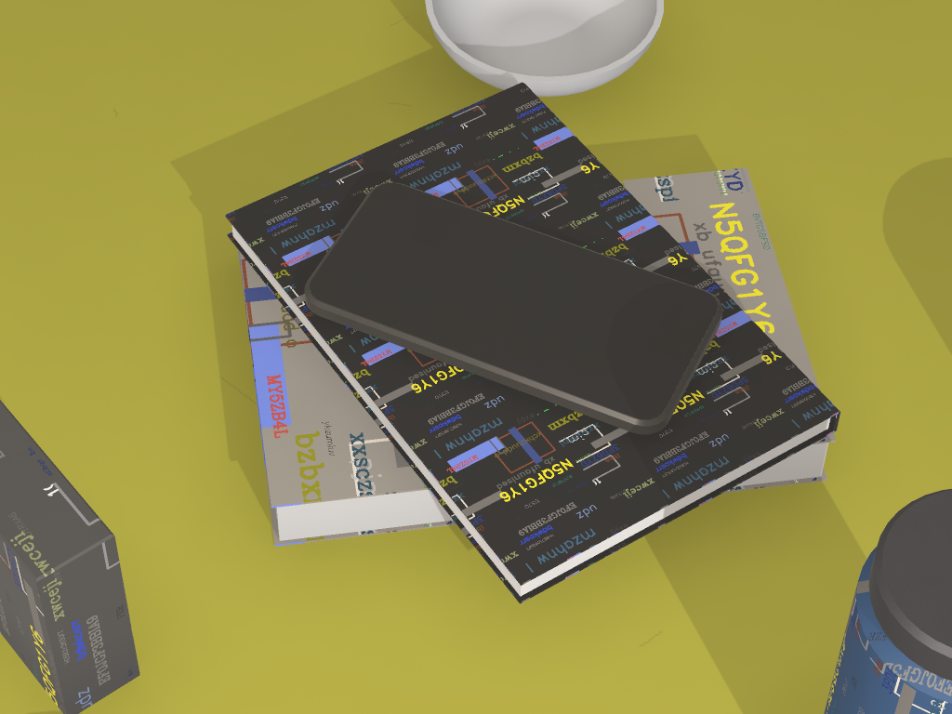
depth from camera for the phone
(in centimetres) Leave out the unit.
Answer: 86
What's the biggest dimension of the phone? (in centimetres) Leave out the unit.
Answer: 14.9
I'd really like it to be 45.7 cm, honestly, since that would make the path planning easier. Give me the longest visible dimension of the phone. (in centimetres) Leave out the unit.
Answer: 14.9
